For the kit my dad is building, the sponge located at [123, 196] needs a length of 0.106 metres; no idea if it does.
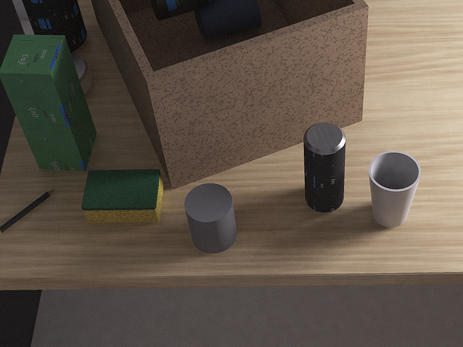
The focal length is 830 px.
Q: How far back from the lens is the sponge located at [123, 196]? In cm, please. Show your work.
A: Real size ≈ 10.7 cm
Edges: (83, 196), (161, 195)
Size in pixels = √((161 − 83)² + (196 − 195)²) = 78 px
Distance from the camera = focal length × real size / size in pixels = 830 × 10.7 / 78 = 113.9 cm
